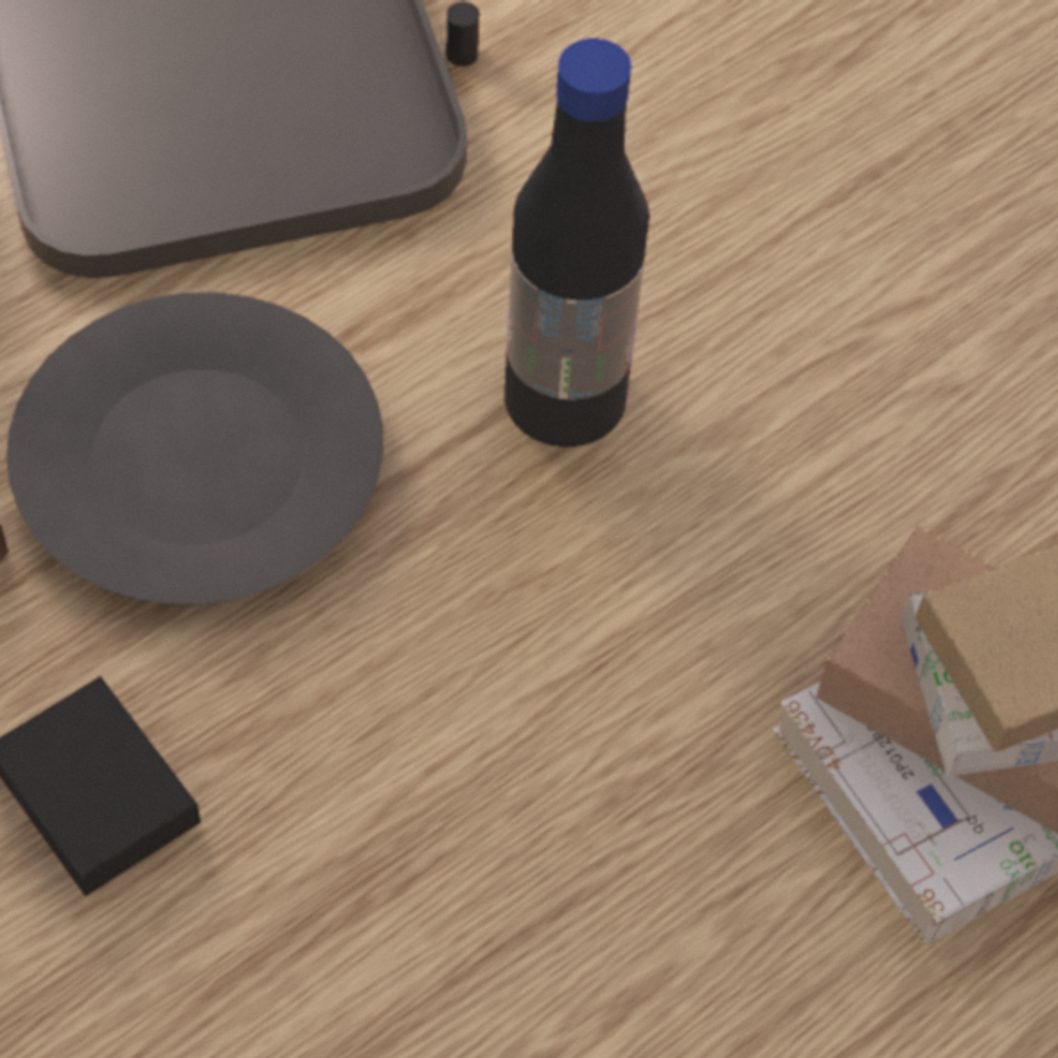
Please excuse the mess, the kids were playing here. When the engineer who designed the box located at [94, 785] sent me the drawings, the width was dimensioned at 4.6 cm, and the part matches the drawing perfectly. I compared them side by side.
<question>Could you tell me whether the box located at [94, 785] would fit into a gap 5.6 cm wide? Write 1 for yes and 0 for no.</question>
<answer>1</answer>
